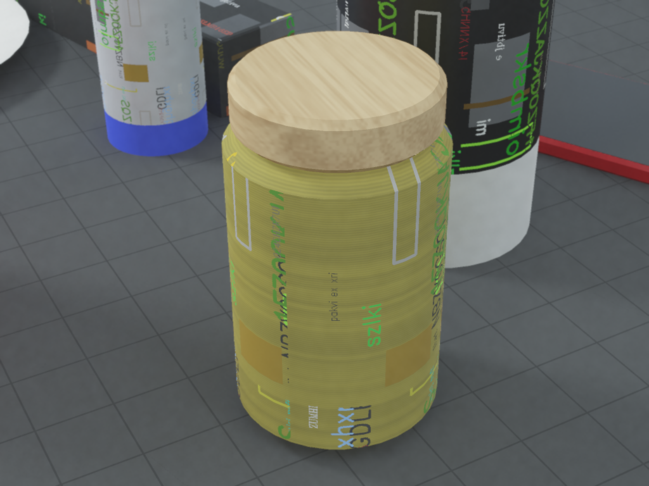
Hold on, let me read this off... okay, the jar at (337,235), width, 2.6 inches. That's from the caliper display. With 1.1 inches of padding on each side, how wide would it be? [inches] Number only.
4.8
